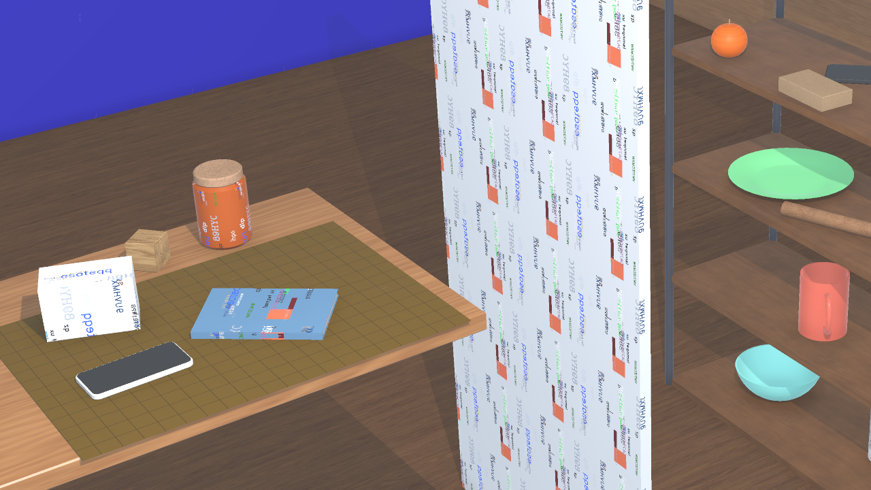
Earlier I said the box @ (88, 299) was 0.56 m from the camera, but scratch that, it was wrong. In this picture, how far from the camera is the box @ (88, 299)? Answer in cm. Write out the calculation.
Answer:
Actual size: about 12.9 cm
Edges: (40, 305), (137, 292)
Apparent size = sqrt((137 - 40)^2 + (305 - 292)^2) = 98 px
Focal length: about 1700 px
Distance = focal length * actual size / apparent size = 1700 * 12.9 / 98 = 223.8 cm
